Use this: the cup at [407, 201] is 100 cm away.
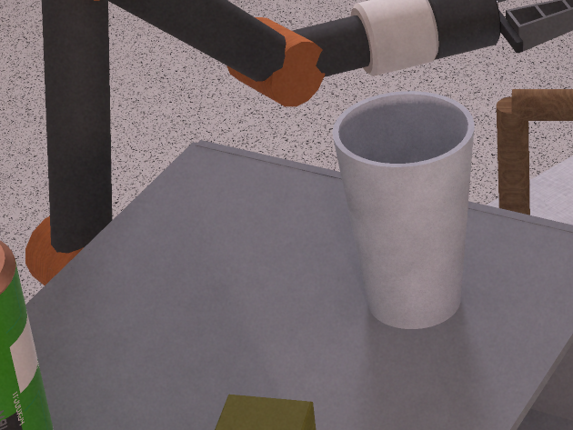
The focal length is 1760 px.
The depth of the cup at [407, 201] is 100 cm.
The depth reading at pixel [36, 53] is 356 cm.
